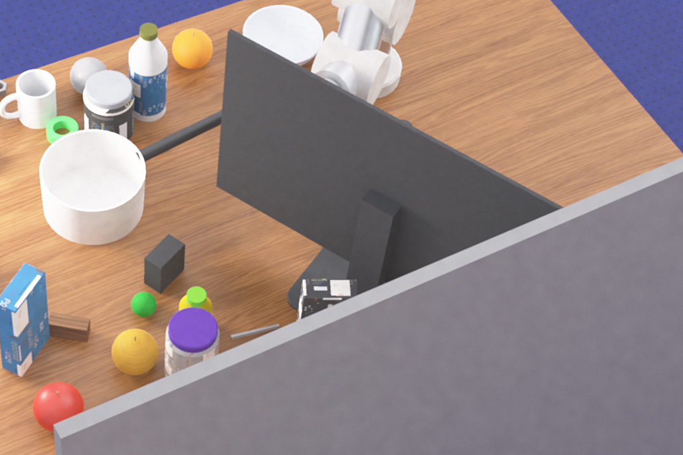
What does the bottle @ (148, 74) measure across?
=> 0.06 meters.
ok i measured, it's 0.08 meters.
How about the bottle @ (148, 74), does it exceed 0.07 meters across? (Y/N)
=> Y.
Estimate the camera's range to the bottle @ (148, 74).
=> 3.32 meters.
